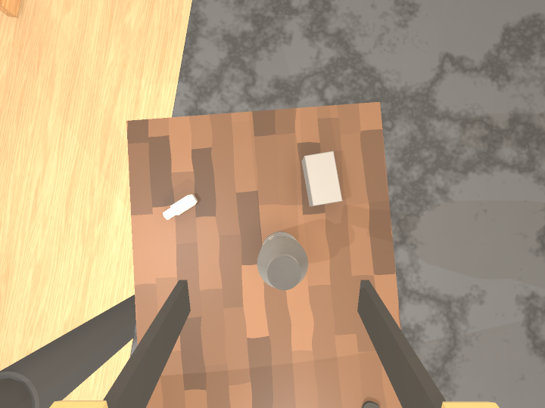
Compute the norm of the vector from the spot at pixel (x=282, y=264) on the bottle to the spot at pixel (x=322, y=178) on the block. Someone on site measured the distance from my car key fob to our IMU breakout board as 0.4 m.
approximately 0.152 m

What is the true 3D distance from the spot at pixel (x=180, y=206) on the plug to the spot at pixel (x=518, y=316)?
approximately 0.51 m

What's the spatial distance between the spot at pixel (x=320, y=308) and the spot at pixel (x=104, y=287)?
approximately 1.069 m

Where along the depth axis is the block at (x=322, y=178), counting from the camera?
approximately 0.332 m

